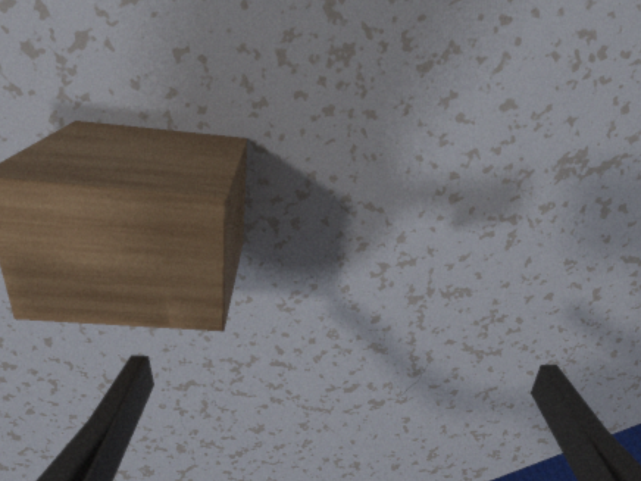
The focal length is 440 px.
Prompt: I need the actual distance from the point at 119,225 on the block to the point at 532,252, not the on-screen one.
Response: ~18.2 cm.

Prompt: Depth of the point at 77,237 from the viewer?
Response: ~12.9 cm.

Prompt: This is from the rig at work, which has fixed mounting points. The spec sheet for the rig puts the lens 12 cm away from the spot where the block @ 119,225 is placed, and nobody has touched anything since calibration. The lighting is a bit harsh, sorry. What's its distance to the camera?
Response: 12 cm.

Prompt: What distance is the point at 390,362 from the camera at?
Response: ~22.9 cm.

